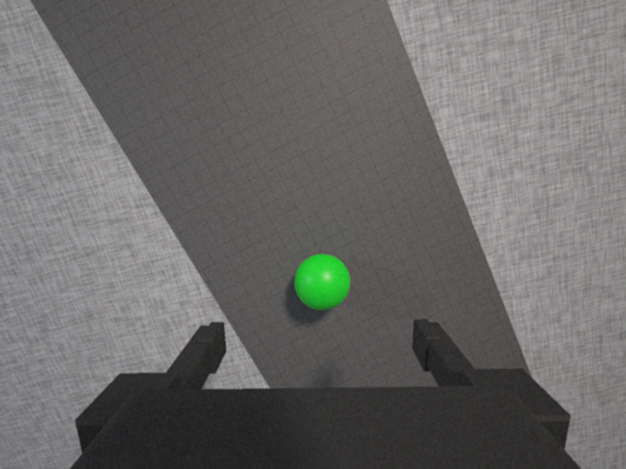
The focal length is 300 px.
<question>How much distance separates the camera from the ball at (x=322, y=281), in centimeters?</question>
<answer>21 cm</answer>
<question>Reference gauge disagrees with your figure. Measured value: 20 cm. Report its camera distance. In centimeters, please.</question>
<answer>20 cm</answer>
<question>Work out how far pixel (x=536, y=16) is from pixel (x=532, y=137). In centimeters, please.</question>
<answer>8 cm</answer>
